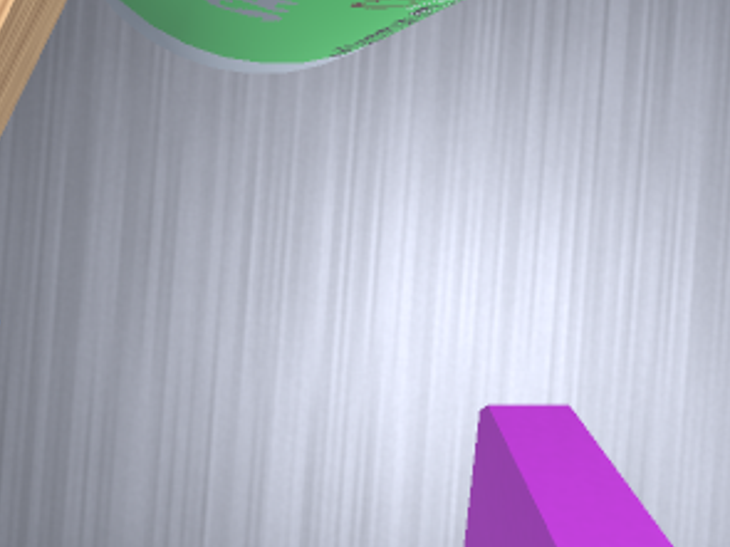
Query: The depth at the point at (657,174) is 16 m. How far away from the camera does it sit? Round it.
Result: About 16 cm, going by the photo. Is 16 m a typo?
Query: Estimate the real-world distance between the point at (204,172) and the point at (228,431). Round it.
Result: 3 cm
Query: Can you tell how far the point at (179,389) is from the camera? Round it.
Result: 15 cm
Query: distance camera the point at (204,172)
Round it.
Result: 15 cm
